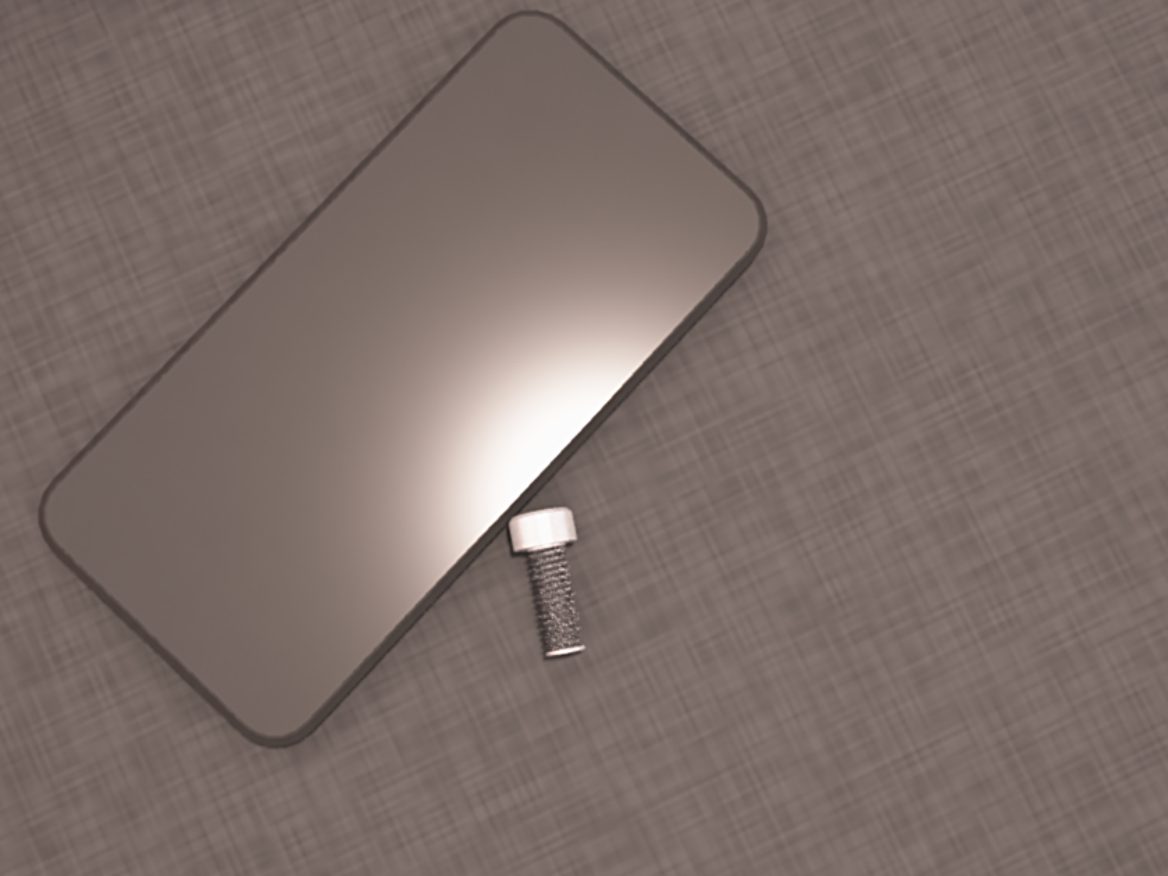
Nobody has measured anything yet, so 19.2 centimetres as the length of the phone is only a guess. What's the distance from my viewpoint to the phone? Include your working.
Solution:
Actual span ≈ 14.5 cm
Edges: (147, 642), (661, 108)
Apparent span = sqrt((661 - 147)^2 + (642 - 108)^2) = 741 px
Focal length ≈ 1620 px
Distance from the camera = focal length * actual span / apparent span = 1620 * 14.5 / 741 = 31.7 cm
